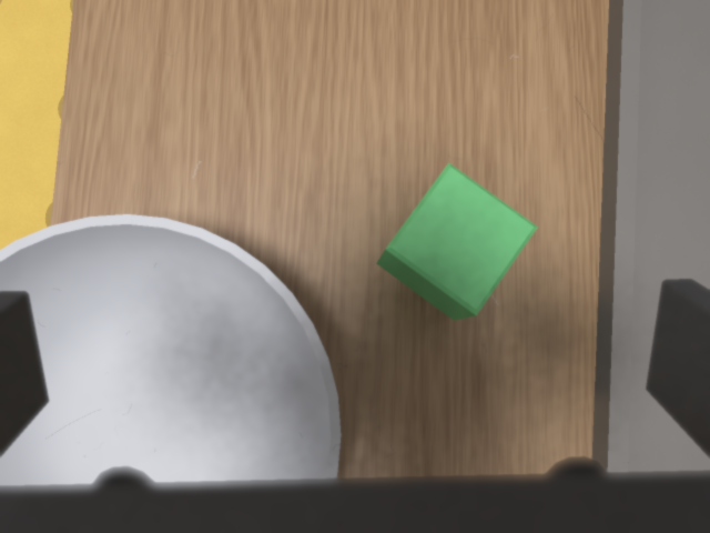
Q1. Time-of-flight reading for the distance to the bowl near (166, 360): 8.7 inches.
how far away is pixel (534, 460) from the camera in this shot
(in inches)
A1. Around 8.9 inches

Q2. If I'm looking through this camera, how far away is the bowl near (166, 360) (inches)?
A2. 8.7 inches

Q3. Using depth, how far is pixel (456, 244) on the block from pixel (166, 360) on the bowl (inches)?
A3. Around 4.4 inches

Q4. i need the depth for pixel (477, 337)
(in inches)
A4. Around 9.1 inches

